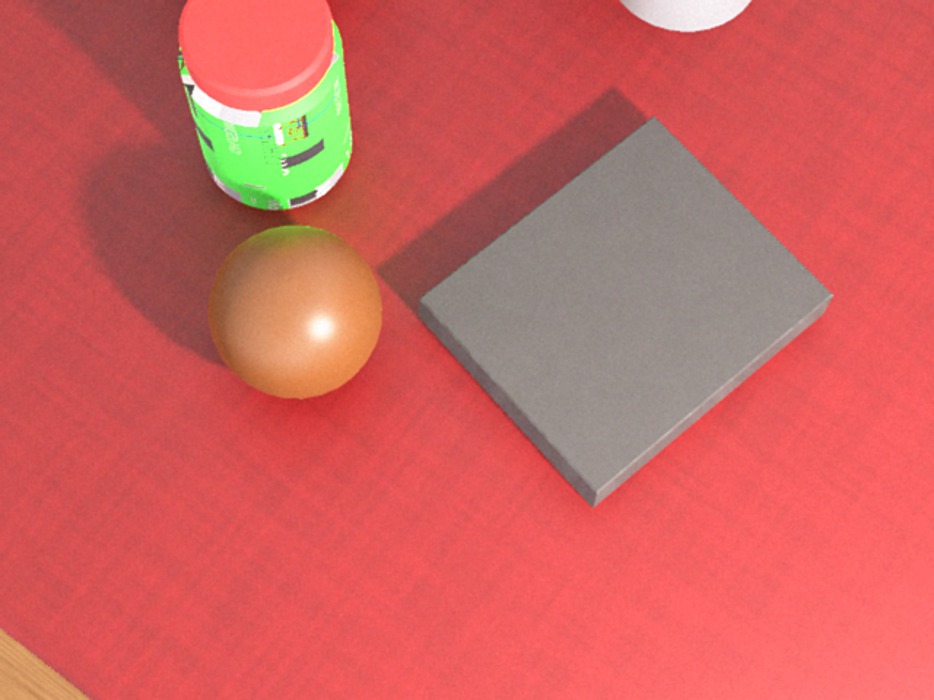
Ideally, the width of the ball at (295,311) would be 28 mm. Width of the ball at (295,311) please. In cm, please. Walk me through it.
Depth ≈ 65.1 cm
Edge pixels: (207, 312), (381, 312)
Span in pixels = 381 - 207 = 174 px
Focal length ≈ 1730 px
Physical span = depth · span in pixels / focal length = 65.1 · 174 / 1730 = 6.5 cm
